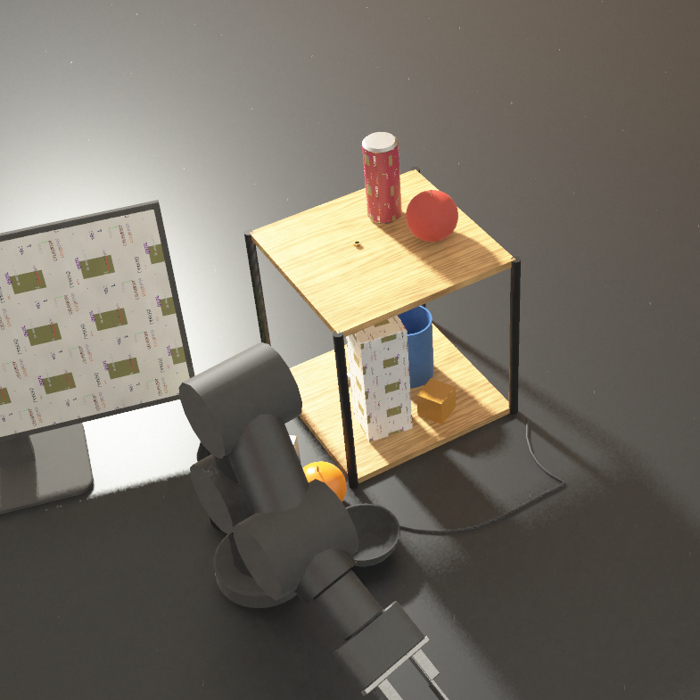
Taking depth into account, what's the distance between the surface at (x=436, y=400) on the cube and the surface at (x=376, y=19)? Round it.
About 1.4 metres, straight-line.
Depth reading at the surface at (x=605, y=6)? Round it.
The camera is 3.1 metres from the surface at (x=605, y=6).
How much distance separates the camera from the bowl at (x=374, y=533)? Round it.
Depth: 1.9 metres.
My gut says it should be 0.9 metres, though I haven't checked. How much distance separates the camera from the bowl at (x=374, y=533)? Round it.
About 1.9 metres from the camera.
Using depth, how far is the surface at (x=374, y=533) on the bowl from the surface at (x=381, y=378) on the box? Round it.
Roughly 0.2 metres in a straight line.
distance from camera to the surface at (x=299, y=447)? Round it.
About 2.1 metres from the camera.
